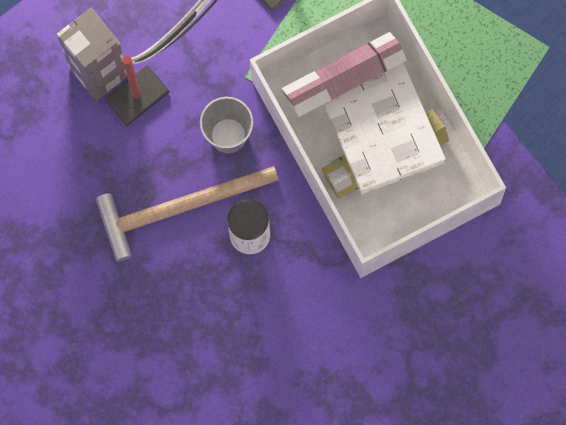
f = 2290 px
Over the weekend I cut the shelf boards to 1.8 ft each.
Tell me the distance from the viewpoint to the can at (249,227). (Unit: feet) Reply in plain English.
11.9 ft, roughly.
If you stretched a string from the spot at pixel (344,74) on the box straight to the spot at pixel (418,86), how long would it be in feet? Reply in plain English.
Around 0.6 ft, point to point.
